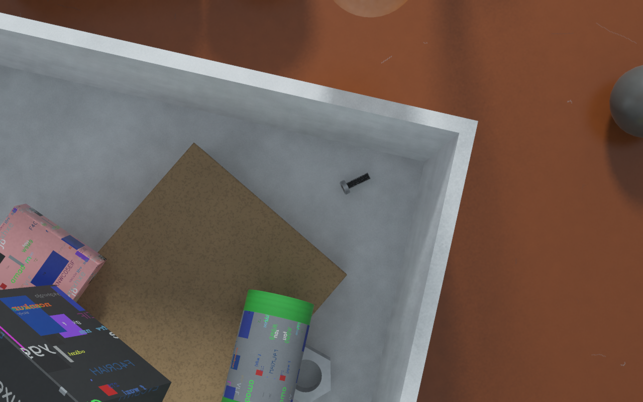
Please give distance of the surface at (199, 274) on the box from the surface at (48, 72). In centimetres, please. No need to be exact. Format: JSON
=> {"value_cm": 20}
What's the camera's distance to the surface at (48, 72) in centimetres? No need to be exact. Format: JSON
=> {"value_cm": 64}
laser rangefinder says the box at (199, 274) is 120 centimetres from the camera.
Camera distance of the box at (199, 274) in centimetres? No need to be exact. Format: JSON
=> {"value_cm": 120}
